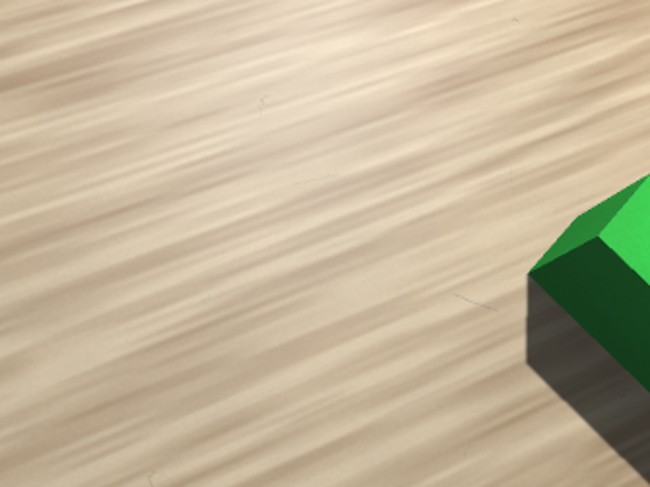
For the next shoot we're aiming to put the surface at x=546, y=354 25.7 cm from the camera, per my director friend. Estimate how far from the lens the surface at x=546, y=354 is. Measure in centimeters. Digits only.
19.7
